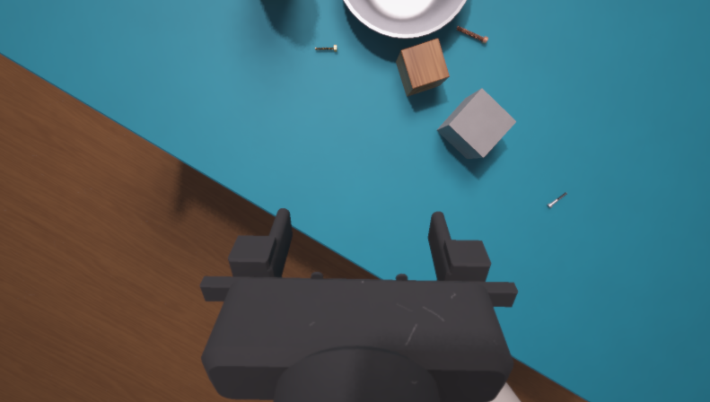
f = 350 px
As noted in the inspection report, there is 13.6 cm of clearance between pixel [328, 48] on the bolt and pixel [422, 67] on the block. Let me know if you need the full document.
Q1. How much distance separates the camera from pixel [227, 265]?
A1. 166.6 cm

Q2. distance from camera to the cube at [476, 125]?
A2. 43.9 cm

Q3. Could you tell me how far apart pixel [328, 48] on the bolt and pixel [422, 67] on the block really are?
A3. 13.6 cm

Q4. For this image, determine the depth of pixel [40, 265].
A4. 164.9 cm

